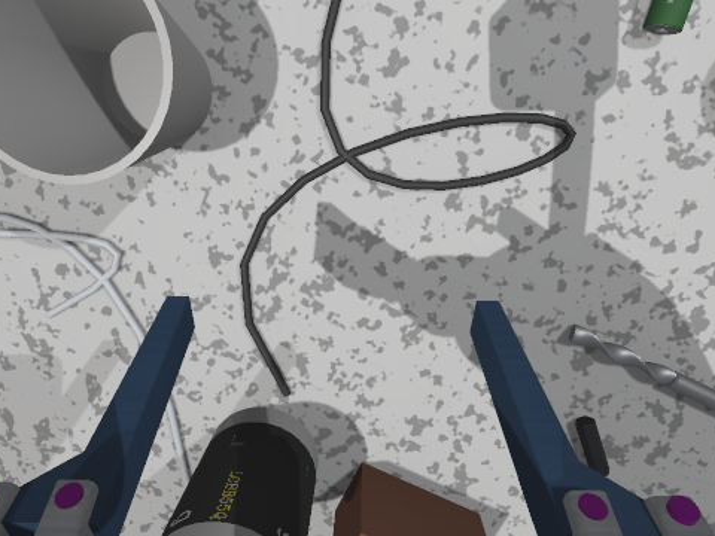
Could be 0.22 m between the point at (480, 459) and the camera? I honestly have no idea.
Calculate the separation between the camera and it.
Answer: around 0.275 m
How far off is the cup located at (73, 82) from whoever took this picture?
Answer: around 0.206 m
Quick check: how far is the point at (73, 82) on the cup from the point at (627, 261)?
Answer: around 0.264 m
